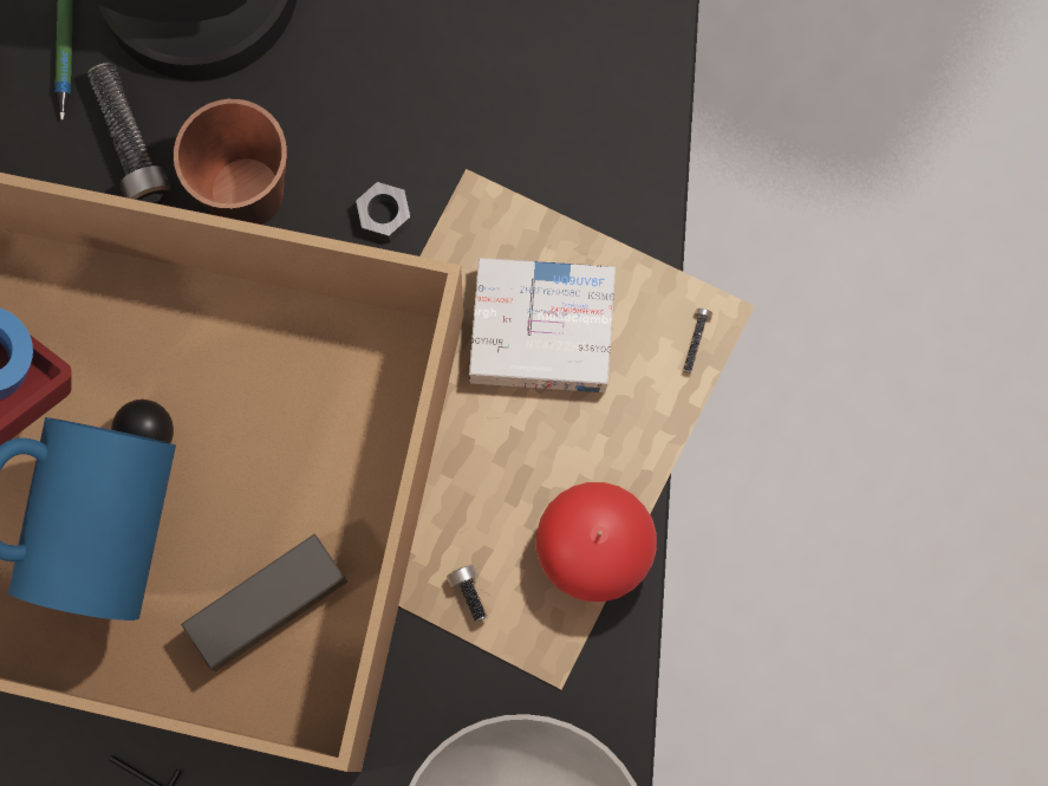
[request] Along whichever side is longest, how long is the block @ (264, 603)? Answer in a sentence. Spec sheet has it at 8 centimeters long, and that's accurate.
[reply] Along its longest axis, the block @ (264, 603) measures 8 centimeters.
